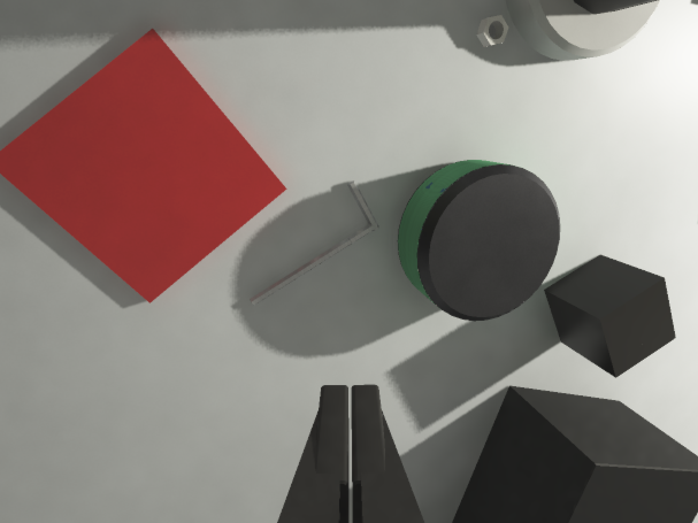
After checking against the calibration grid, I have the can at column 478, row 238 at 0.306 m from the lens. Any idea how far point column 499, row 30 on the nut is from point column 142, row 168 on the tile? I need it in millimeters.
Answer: 258 mm.
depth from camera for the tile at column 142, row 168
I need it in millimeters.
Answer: 272 mm.
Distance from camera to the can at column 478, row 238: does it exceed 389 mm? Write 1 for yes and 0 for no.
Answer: 0
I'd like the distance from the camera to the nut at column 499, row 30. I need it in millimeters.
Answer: 310 mm.
